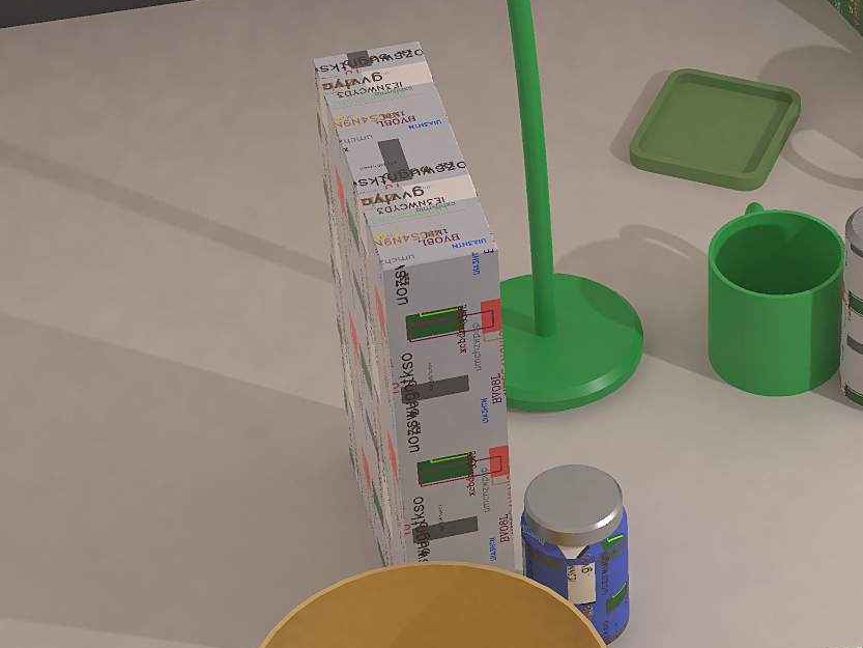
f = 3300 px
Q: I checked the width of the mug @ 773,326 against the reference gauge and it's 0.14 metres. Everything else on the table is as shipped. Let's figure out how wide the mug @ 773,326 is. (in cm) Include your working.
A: Physical span ≈ 14.0 cm (given)
No estimate is needed, so the answer is 14.0 cm.
